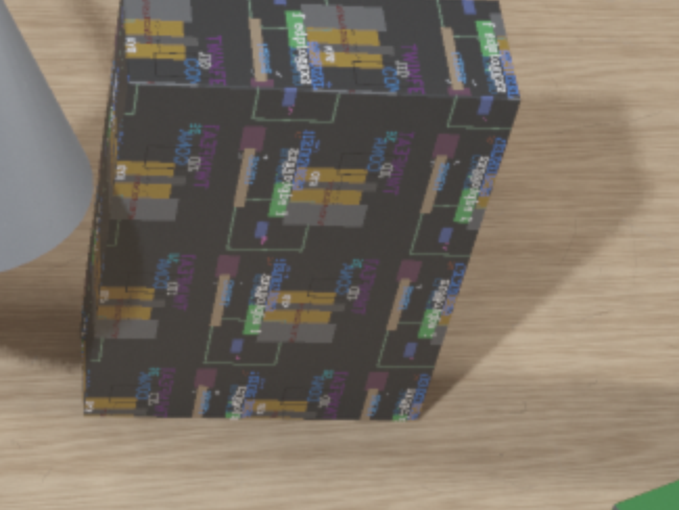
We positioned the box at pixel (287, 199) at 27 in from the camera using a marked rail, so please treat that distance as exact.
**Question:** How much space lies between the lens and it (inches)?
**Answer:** 27 in

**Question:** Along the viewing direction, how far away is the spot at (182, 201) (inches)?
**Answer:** 26.8 in

